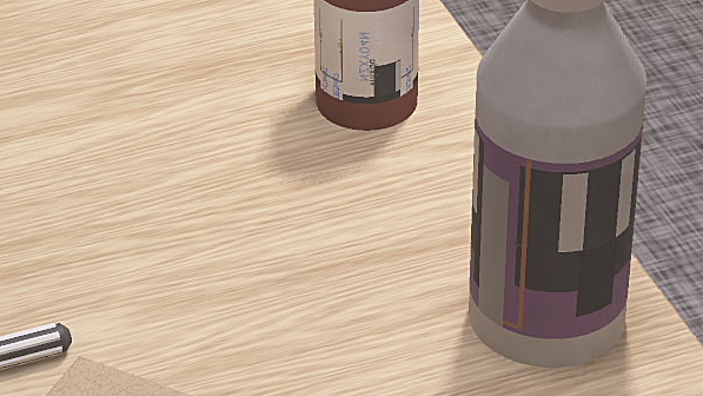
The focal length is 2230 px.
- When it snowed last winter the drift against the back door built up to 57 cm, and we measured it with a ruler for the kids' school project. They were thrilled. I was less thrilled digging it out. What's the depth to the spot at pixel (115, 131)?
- 100.6 cm
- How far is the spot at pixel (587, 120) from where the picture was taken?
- 81.1 cm
